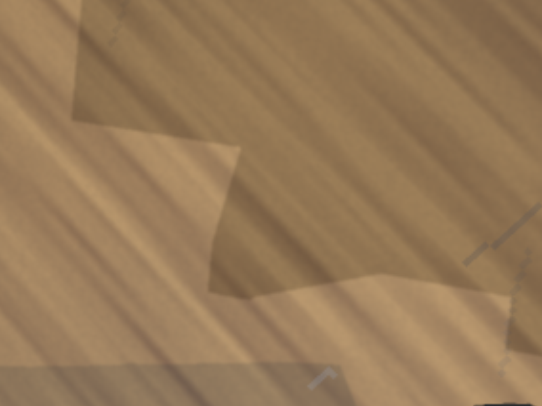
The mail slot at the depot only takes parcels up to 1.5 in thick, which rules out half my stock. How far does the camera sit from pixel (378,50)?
about 4.5 in
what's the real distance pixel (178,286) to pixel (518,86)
about 1.6 in
